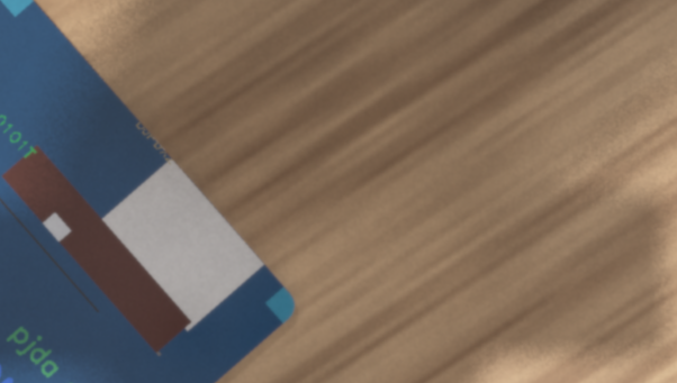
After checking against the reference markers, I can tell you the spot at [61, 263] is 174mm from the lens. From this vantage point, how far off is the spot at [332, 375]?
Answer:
approximately 177mm
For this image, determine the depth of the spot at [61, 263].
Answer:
174mm
